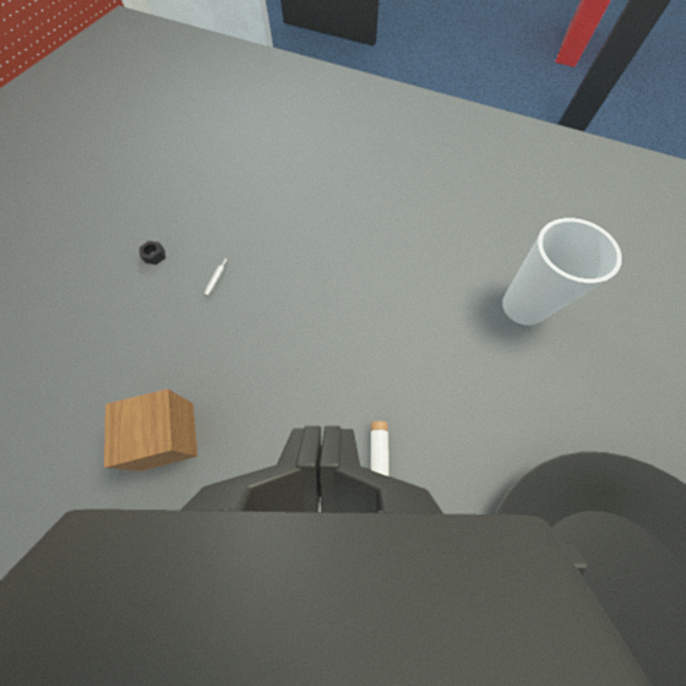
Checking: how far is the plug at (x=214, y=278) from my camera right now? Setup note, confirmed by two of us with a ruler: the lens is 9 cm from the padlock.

40.7 cm.

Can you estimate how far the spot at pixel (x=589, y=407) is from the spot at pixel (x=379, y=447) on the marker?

22.5 cm.

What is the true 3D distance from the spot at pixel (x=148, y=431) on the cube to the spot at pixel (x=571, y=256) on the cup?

43.5 cm.

